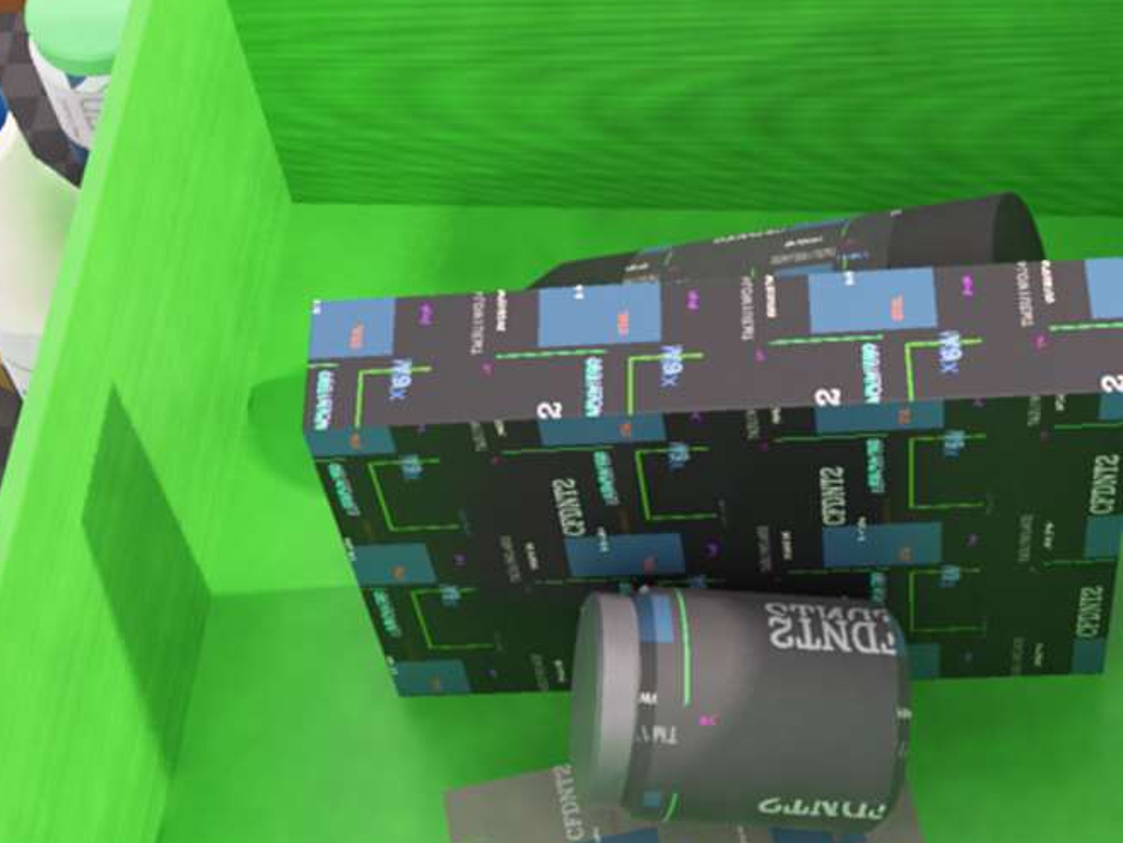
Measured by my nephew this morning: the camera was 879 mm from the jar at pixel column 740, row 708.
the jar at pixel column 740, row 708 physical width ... 81 mm
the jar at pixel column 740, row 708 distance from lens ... 879 mm
